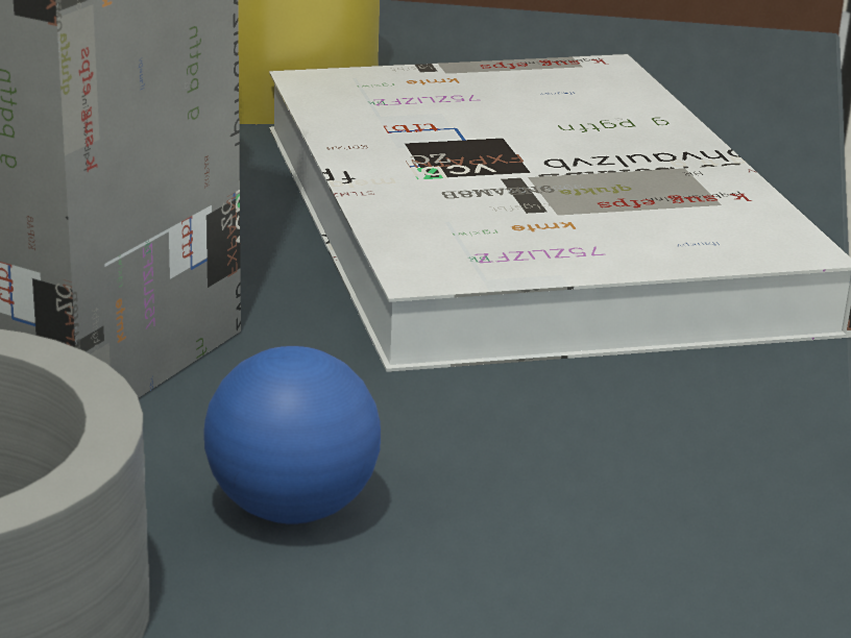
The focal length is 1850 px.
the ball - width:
0.041m
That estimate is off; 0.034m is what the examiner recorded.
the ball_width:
0.034m
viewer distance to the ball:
0.349m
